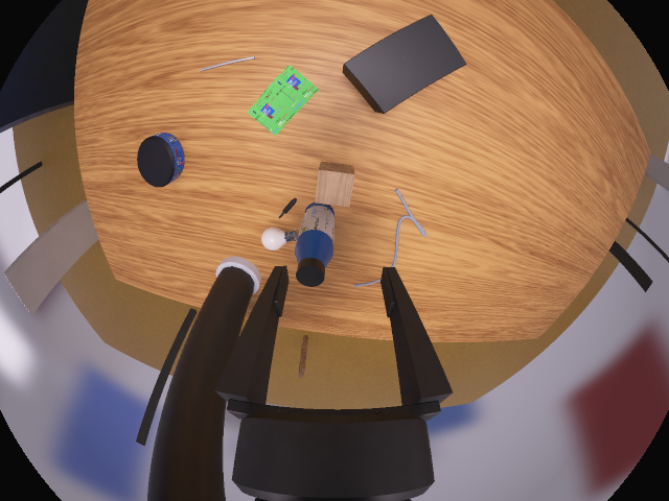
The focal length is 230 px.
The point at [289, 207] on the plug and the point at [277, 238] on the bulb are 50 millimeters apart.
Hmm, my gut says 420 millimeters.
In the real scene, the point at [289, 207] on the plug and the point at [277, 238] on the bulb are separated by 50 millimeters, point to point.
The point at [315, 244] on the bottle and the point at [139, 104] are 376 millimeters apart.
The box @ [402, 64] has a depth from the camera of 170 millimeters.
